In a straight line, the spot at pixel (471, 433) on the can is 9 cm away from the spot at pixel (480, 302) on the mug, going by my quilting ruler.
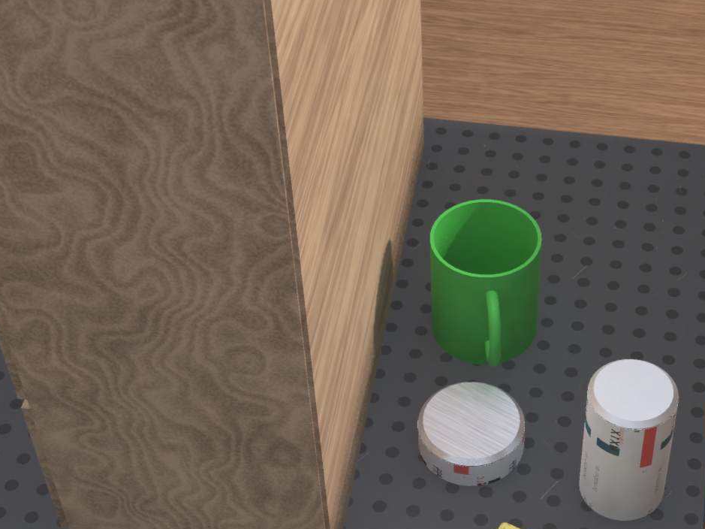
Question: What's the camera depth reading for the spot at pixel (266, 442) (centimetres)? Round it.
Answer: Around 83 cm.

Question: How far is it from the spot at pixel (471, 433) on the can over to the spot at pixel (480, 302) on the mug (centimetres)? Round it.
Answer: 9 cm.

